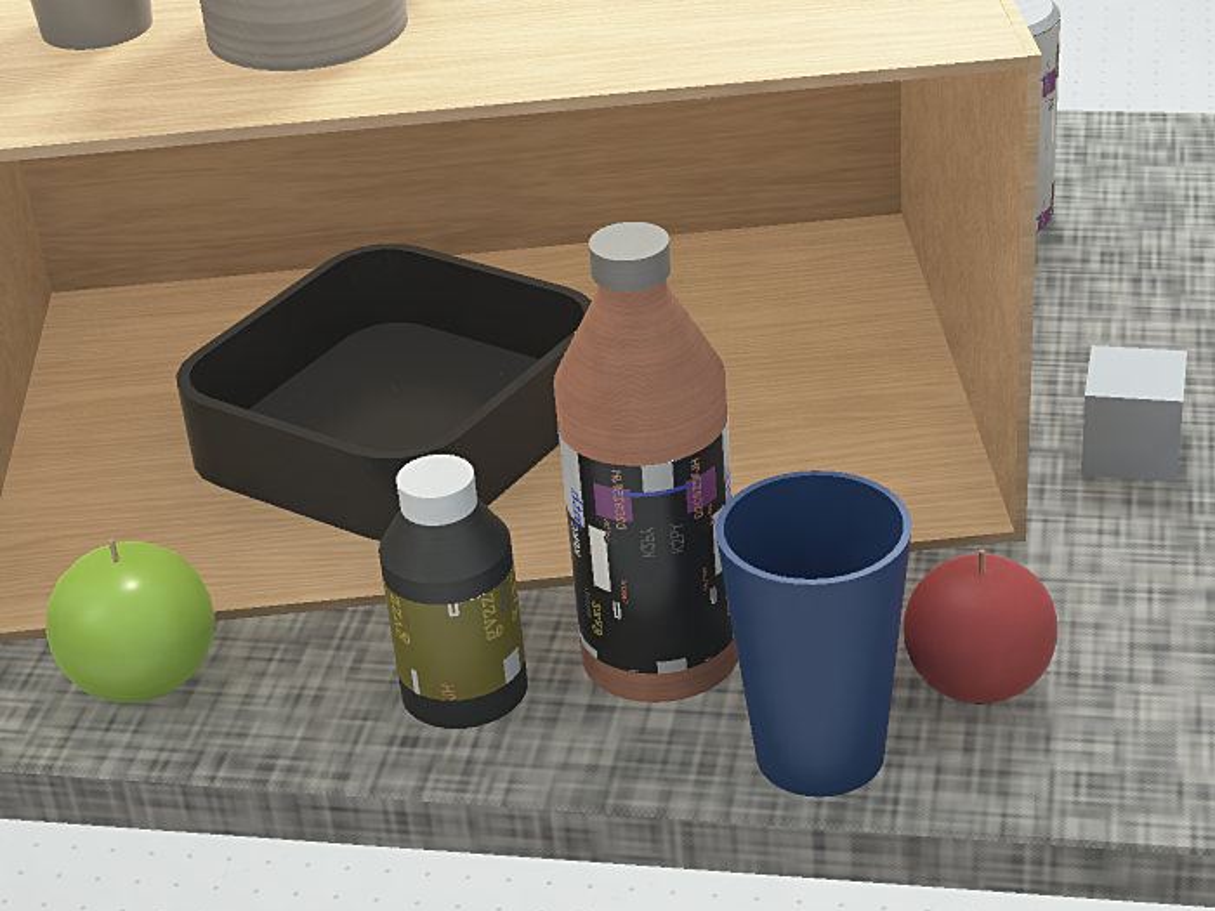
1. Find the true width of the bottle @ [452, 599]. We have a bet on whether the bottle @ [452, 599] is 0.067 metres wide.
0.051 metres
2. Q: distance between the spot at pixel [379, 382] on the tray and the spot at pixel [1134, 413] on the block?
0.368 metres
